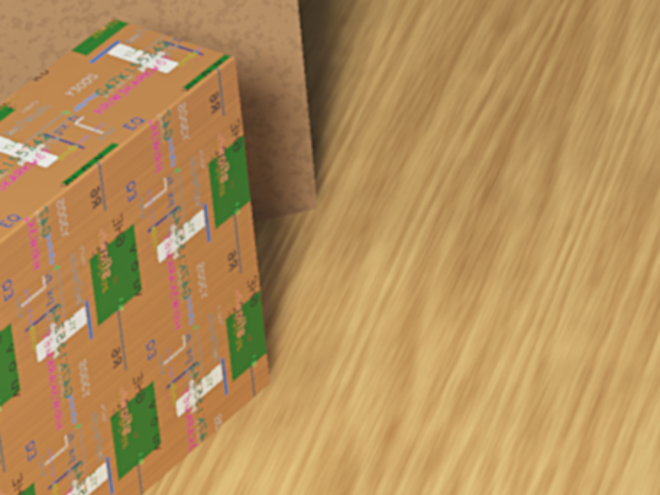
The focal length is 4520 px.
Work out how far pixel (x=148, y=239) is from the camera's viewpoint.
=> ~1.65 meters
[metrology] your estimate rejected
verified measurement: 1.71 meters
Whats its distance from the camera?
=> 1.71 meters
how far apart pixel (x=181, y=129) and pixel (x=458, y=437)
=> ~0.17 meters
